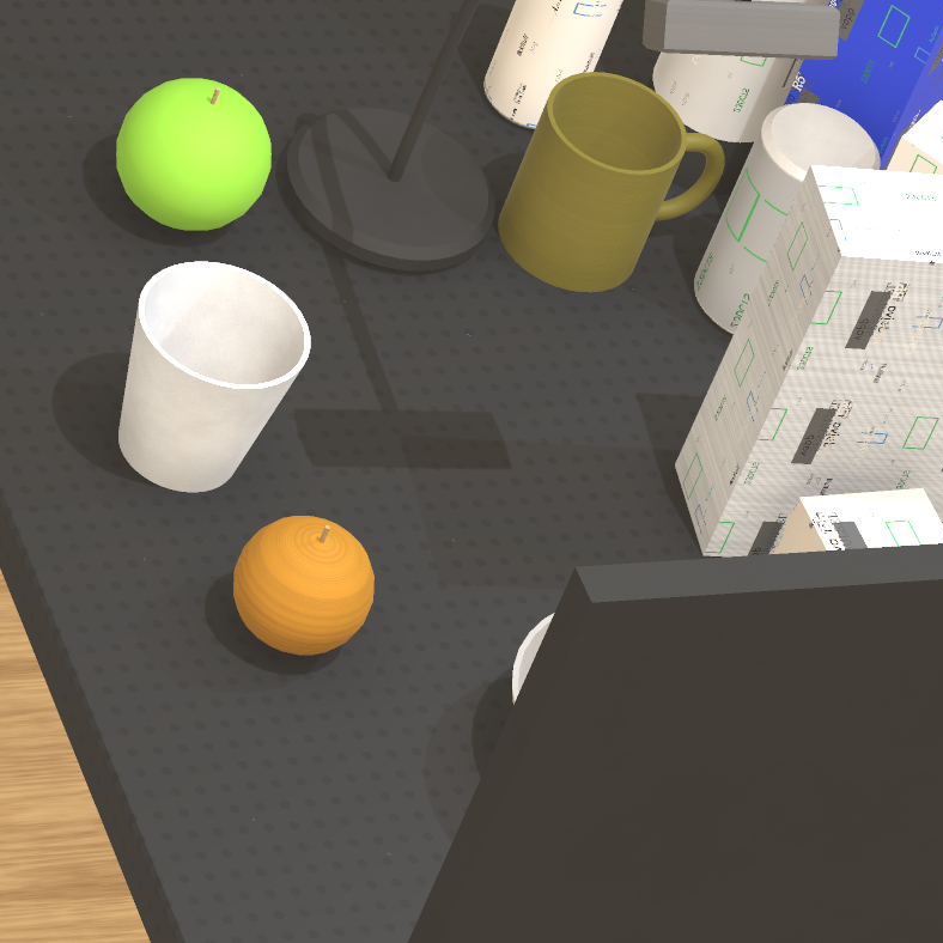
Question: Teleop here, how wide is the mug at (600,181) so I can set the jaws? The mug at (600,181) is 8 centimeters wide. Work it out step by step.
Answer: Actual size: about 8.0 cm (your figure)
No estimate is needed, so the answer is 8.0 cm.
